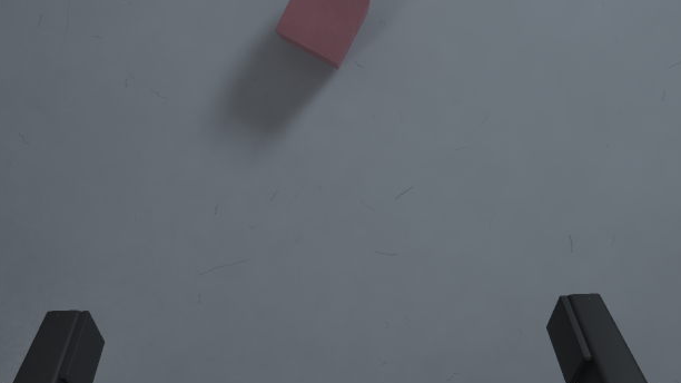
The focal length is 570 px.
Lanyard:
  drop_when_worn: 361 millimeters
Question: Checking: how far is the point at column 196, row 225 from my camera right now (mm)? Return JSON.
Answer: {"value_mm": 347}

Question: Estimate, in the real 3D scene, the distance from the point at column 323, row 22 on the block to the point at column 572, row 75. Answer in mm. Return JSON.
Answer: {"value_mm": 151}

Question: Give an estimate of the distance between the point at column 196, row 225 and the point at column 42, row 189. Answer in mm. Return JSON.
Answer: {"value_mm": 96}

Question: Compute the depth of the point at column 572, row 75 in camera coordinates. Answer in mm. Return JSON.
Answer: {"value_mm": 333}

